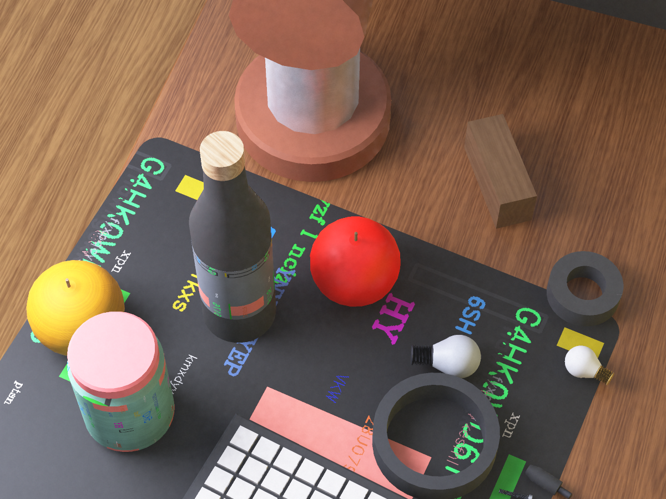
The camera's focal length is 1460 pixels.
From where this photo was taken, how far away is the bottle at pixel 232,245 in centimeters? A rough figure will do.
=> 106
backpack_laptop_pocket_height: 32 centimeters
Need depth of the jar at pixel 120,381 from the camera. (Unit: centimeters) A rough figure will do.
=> 104
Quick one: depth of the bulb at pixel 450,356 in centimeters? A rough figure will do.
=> 114
